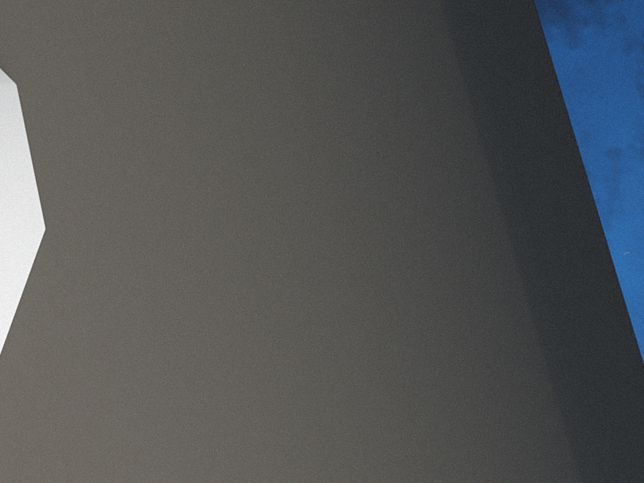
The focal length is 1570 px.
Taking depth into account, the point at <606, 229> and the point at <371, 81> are 446mm apart.
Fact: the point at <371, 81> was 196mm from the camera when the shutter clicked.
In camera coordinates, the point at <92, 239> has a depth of 190mm.
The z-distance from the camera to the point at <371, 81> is 196mm.
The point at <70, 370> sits 190mm from the camera.
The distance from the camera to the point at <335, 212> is 189mm.
